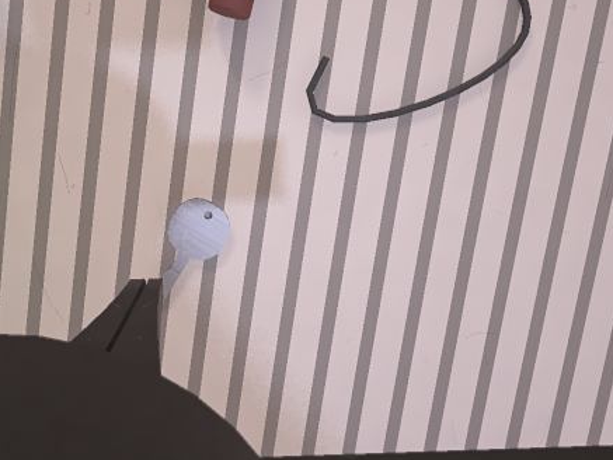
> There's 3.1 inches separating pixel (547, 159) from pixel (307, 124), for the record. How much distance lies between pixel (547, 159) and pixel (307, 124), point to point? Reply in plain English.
You said it's 3.1 inches.
